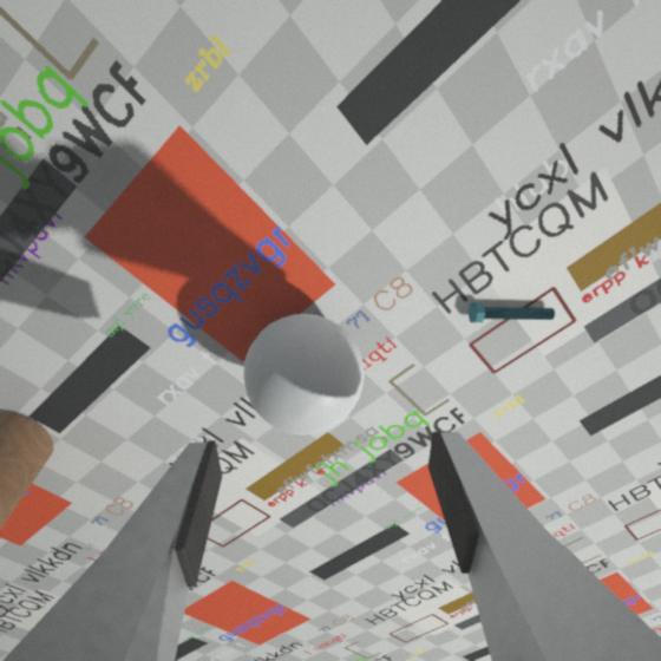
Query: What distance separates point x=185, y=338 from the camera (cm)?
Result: 16.2 centimetres
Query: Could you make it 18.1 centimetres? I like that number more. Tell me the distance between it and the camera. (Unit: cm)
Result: 16.2 centimetres
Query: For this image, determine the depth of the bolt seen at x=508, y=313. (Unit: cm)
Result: 15.8 centimetres
